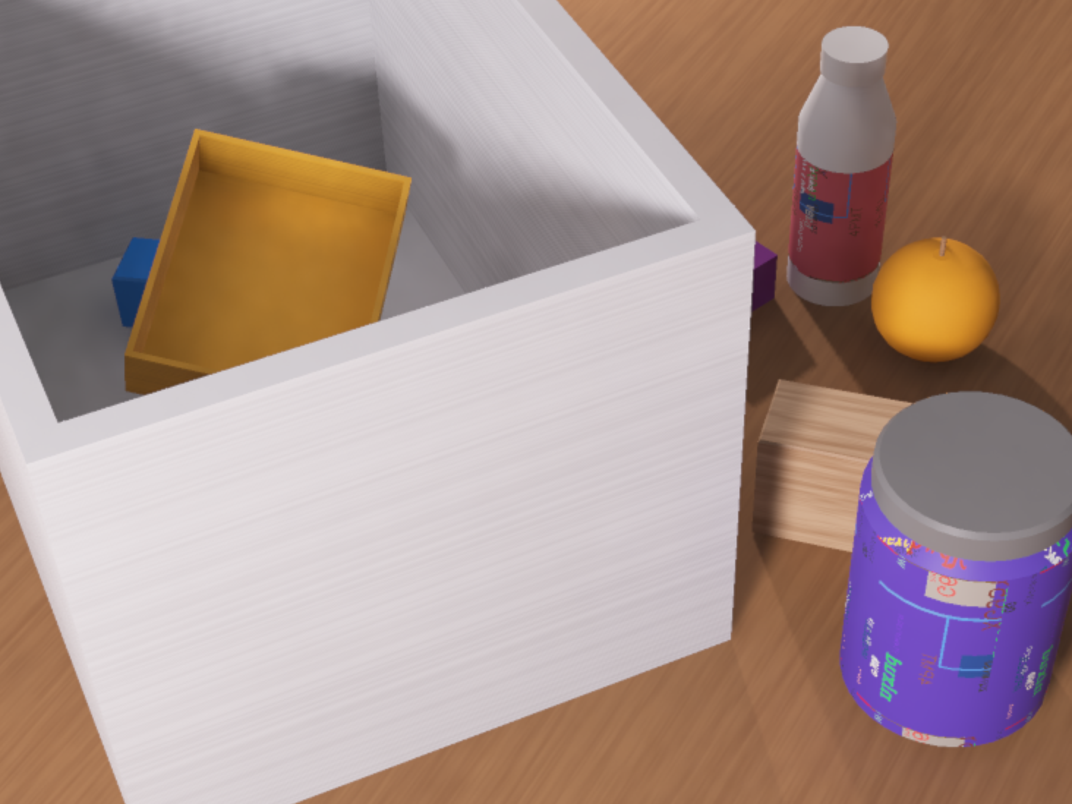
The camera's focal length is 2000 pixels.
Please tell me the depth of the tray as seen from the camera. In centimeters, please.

88.3

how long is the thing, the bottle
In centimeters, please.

14.2

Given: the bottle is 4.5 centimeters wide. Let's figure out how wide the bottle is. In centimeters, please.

4.5

